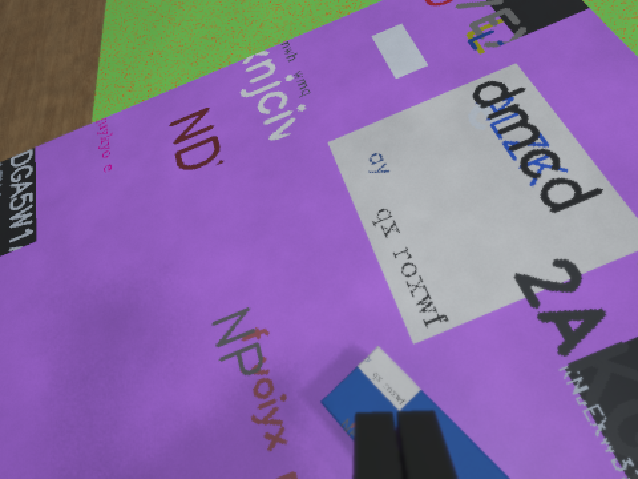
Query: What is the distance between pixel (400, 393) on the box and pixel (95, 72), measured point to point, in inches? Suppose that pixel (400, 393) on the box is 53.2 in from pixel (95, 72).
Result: 53.2 in
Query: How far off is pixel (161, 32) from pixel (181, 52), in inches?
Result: 0.9 in
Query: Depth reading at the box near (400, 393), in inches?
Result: 5.5 in
